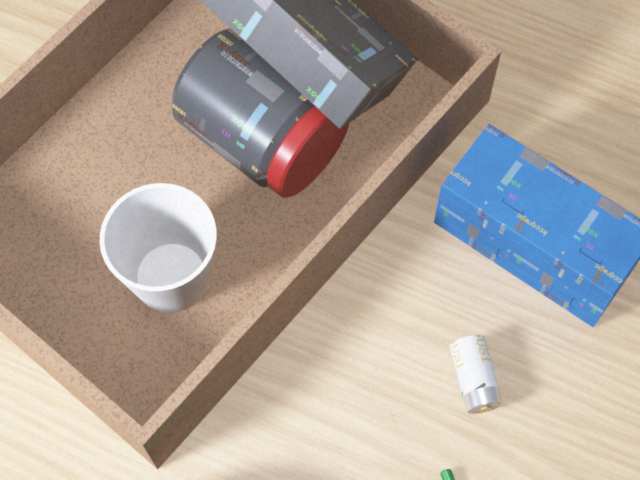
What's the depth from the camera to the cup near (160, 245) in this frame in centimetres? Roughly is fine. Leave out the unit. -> 92
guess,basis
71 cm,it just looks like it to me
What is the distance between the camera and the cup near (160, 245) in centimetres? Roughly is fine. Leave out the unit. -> 92
